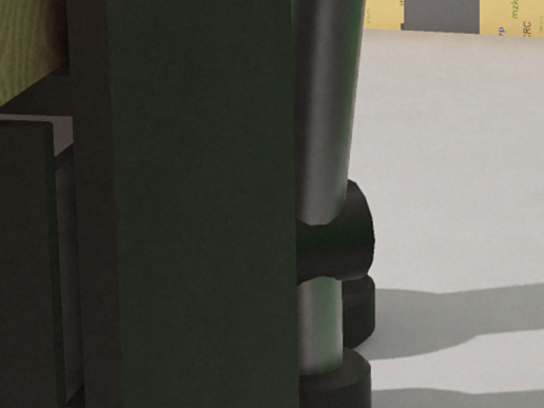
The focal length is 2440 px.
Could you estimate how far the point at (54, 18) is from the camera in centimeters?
98.8
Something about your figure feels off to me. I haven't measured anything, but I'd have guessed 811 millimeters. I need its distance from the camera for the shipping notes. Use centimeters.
98.8
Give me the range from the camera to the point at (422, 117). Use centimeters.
214.9
